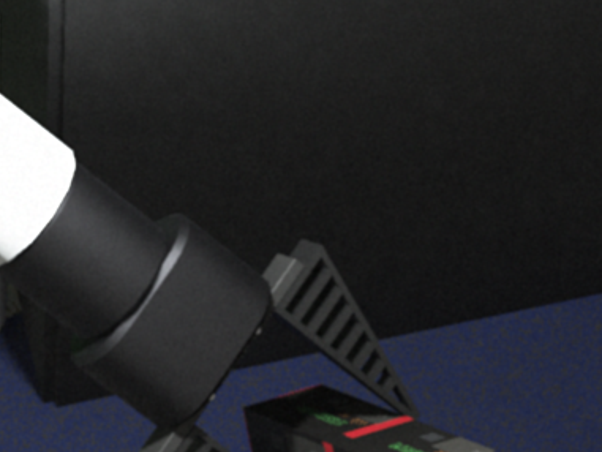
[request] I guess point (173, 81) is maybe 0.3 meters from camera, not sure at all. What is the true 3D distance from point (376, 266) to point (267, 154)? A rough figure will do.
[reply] approx. 0.2 meters
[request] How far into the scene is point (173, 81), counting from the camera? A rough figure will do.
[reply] approx. 1.9 meters
